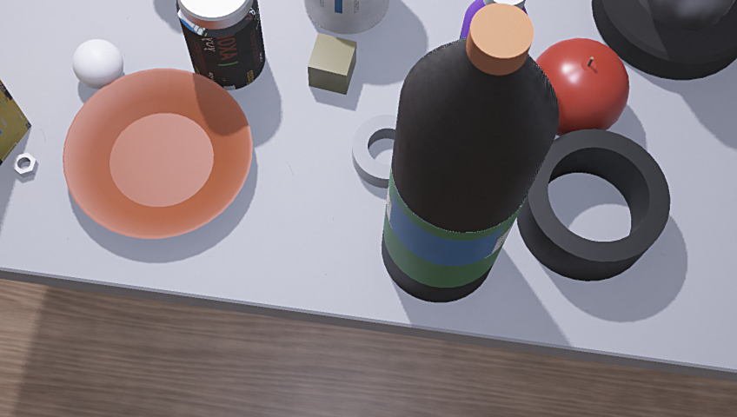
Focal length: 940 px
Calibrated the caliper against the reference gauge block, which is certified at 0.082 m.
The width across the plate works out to 0.145 m.
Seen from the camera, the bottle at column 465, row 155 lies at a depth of 0.486 m.
